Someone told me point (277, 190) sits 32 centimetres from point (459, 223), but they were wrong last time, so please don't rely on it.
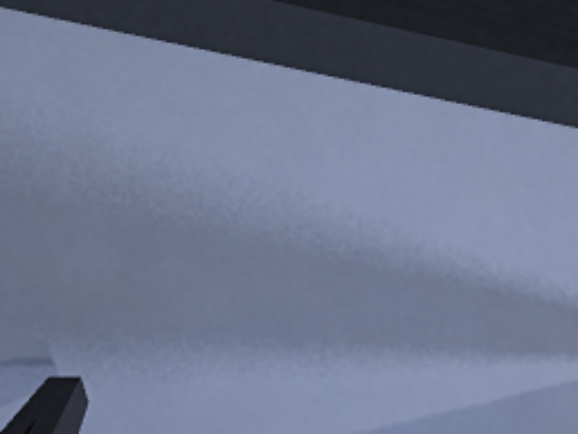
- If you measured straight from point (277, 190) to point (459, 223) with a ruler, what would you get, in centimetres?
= 2
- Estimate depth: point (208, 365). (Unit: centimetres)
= 11.6
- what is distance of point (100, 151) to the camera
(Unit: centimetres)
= 9.6
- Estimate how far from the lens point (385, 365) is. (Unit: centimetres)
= 11.3
